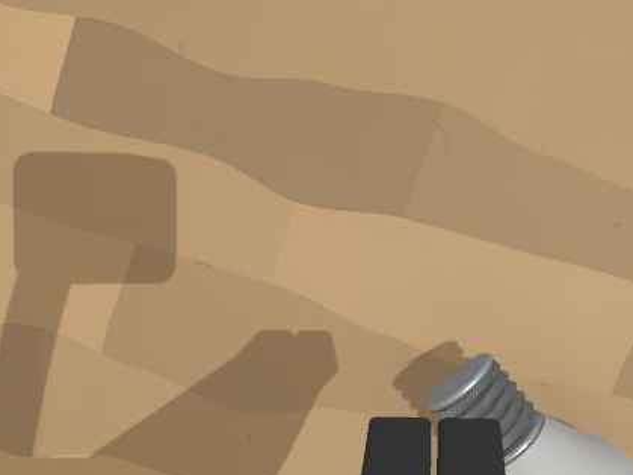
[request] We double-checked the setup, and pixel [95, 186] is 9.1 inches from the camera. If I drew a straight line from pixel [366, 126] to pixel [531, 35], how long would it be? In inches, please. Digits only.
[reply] 2.5
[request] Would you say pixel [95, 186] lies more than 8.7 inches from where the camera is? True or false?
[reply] True.
